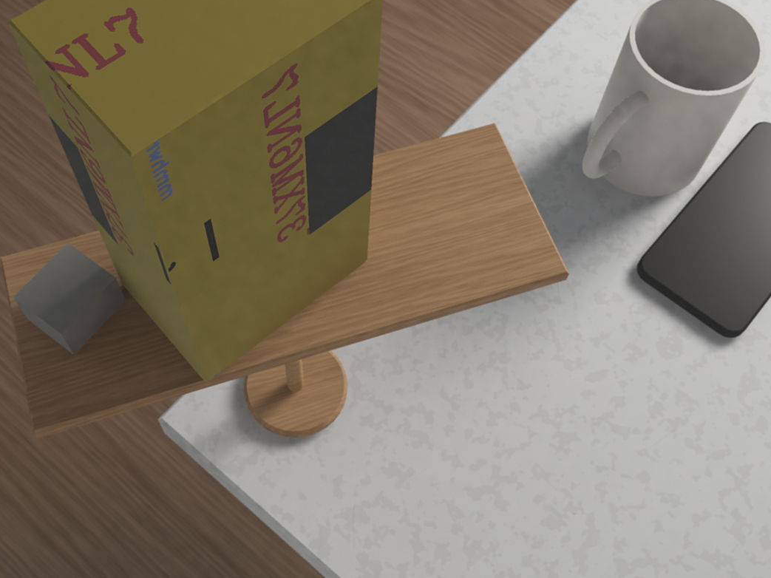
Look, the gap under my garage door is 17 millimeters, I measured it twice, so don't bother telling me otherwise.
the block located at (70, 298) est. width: 35 millimeters
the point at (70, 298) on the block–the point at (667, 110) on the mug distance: 366 millimeters
